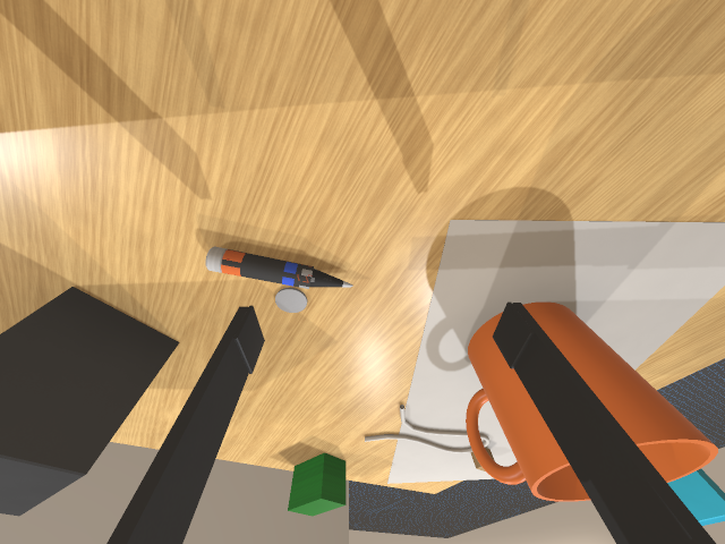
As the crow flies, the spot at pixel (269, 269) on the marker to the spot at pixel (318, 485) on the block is 0.296 m.
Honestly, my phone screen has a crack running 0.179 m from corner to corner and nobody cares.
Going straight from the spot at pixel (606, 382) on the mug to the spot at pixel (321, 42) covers 0.214 m.
